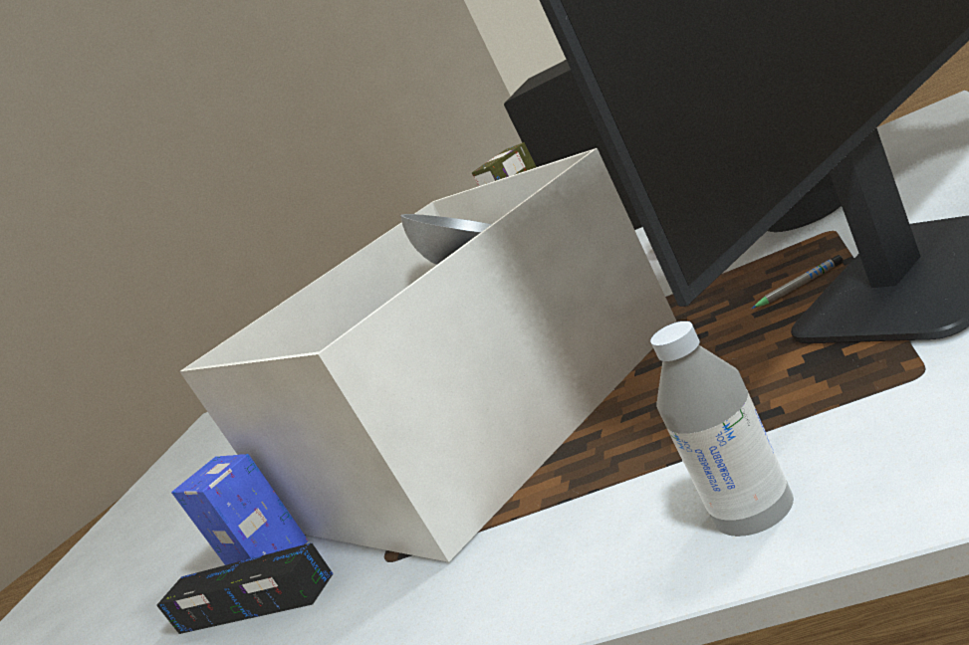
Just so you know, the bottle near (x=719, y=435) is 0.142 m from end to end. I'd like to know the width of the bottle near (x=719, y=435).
Around 0.052 m
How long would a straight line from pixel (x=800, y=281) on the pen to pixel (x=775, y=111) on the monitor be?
Around 0.252 m
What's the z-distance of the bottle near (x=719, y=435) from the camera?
Around 0.524 m
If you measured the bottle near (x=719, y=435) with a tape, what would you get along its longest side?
0.142 m
